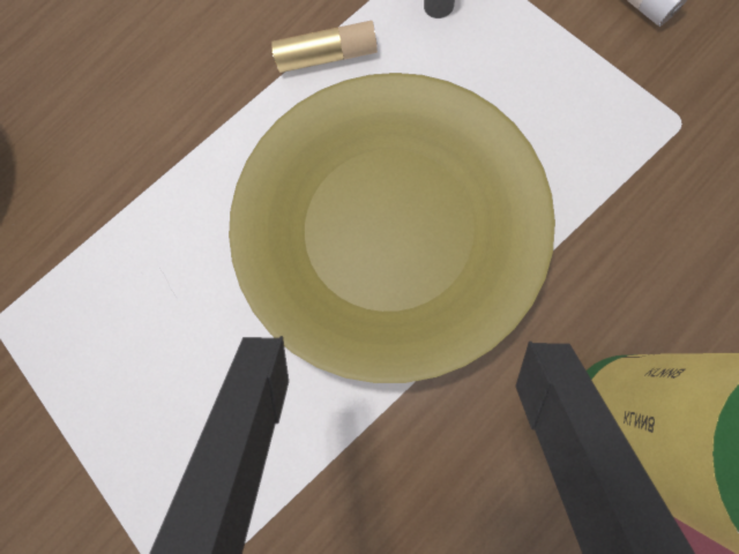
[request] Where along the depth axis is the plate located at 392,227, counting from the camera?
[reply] 0.233 m.
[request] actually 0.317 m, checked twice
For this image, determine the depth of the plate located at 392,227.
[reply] 0.317 m.
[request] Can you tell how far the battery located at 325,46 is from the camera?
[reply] 0.337 m.
